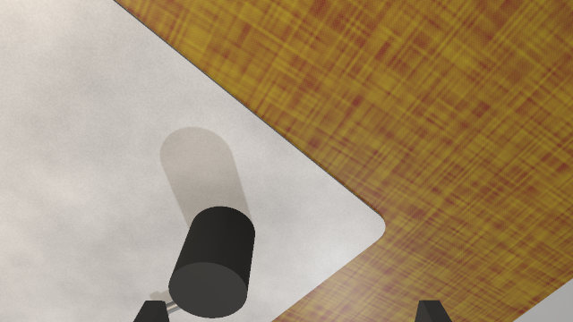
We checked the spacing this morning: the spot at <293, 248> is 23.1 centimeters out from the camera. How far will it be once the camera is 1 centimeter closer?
22.1 centimeters
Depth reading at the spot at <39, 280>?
24.7 centimeters
